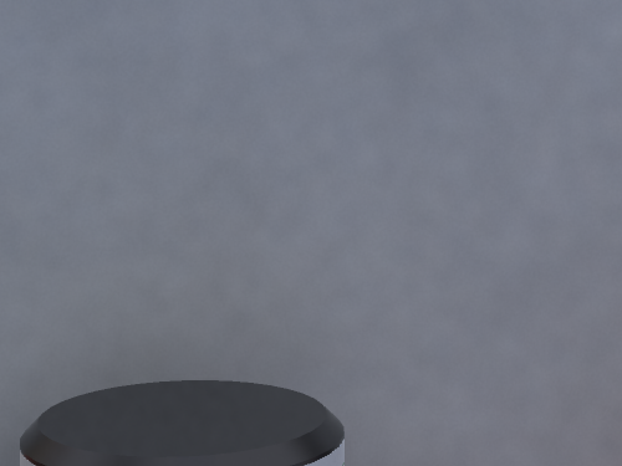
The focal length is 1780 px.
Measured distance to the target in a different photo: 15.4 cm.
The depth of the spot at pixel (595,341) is 49.1 cm.
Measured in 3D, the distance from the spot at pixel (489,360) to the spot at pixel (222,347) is 7.4 cm.
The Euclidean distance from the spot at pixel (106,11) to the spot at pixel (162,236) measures 5.9 cm.
